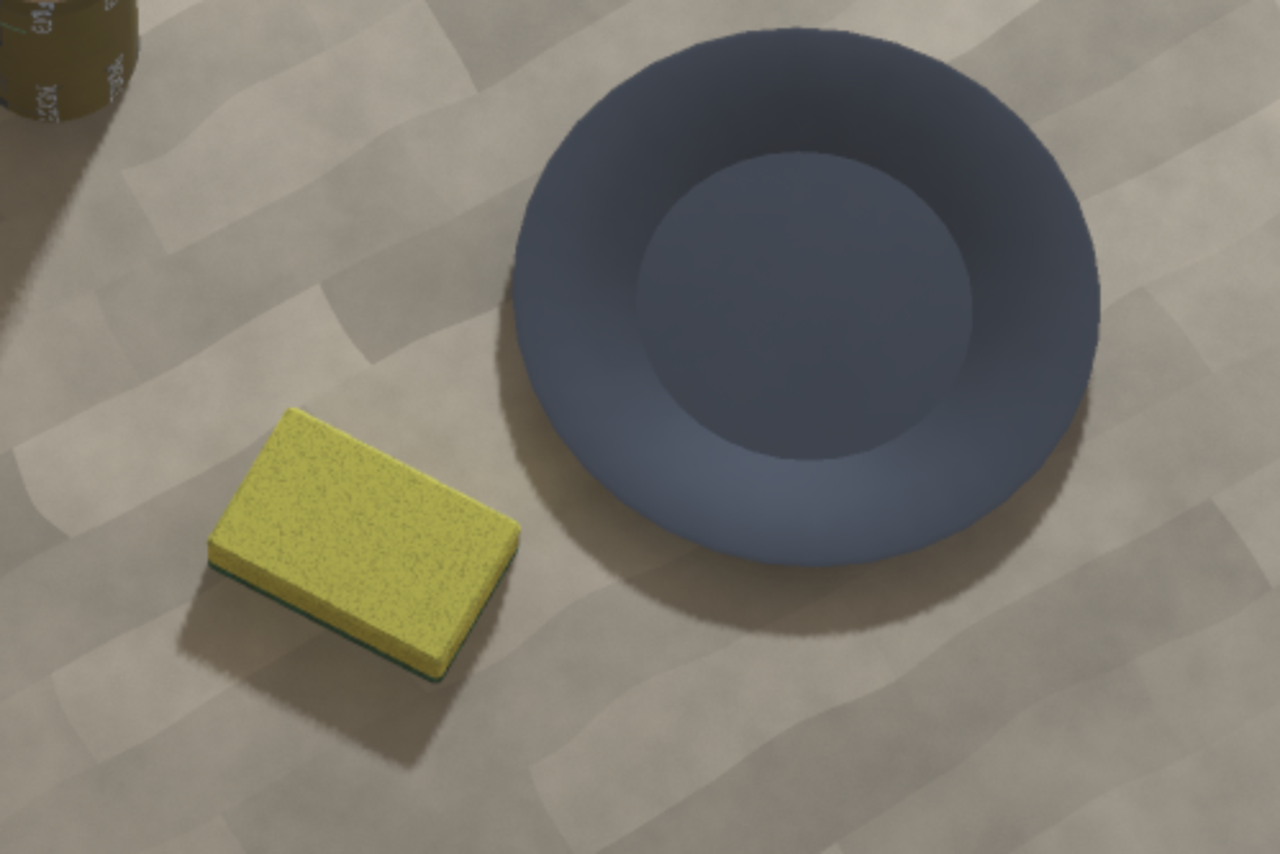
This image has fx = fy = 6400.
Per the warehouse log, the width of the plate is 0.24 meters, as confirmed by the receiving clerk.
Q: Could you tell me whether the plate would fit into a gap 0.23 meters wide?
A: no
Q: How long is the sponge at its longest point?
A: roughly 0.11 meters
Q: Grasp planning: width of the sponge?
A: roughly 0.07 meters
